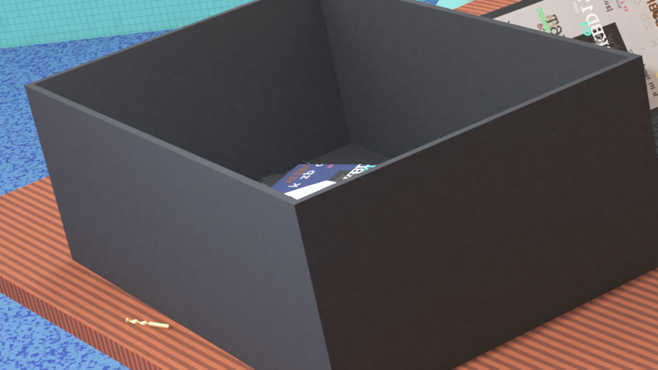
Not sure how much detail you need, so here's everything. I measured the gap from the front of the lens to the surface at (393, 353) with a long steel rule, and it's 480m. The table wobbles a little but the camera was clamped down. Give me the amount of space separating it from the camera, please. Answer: Roughly 1.76m. The 480m figure must have the wrong number or unit.
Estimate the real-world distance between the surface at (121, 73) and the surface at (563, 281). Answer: 0.63m
